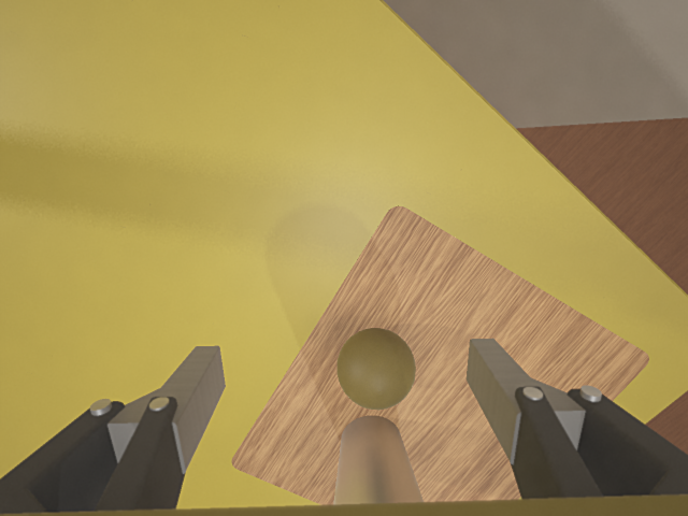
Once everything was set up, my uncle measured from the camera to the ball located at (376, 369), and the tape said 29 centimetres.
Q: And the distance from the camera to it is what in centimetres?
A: 29
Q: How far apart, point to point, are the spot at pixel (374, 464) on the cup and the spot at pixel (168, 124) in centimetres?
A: 32.8
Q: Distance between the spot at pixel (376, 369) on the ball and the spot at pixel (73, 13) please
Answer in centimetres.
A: 34.6
